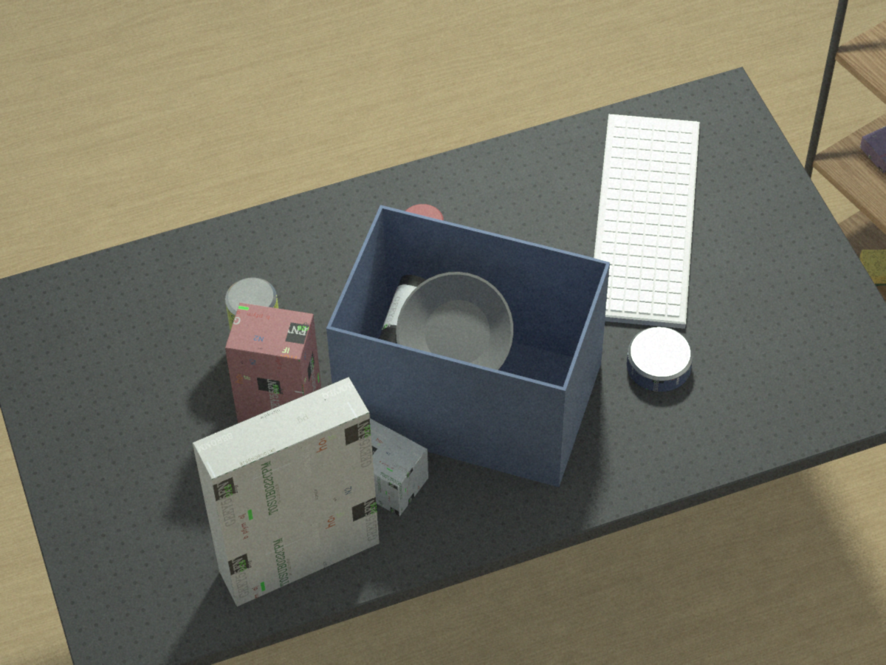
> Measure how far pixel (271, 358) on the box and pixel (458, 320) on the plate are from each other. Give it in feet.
0.8
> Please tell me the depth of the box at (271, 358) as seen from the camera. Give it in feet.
8.2
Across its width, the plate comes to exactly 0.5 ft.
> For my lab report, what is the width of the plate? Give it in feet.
0.5
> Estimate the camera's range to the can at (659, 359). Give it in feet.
9.5
